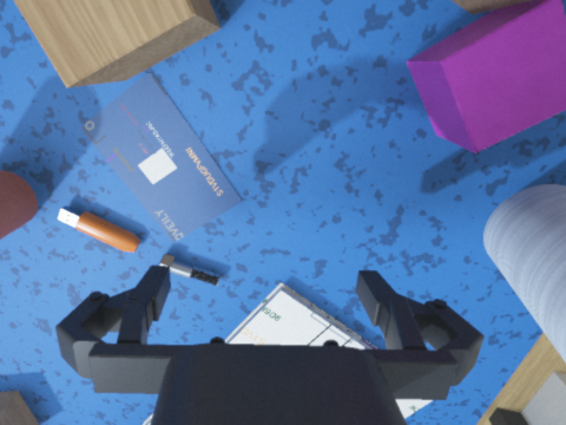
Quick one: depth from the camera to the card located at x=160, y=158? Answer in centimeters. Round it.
19
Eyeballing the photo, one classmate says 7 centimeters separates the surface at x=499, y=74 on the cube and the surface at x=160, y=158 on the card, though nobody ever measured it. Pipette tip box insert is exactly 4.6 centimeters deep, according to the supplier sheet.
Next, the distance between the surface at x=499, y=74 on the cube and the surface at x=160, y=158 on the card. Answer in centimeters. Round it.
16
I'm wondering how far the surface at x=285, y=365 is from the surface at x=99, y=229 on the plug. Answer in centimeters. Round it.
16
